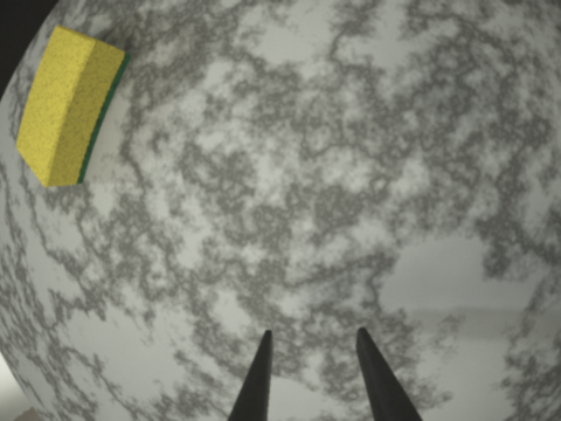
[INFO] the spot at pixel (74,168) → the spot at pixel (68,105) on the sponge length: 54 millimeters
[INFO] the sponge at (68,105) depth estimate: 150 millimeters
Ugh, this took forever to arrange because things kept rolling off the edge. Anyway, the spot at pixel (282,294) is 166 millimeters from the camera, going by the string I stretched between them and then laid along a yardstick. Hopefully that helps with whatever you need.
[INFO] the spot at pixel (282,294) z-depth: 166 millimeters
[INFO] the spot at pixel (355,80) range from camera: 139 millimeters
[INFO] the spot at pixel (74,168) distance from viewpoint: 185 millimeters
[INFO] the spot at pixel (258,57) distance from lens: 151 millimeters
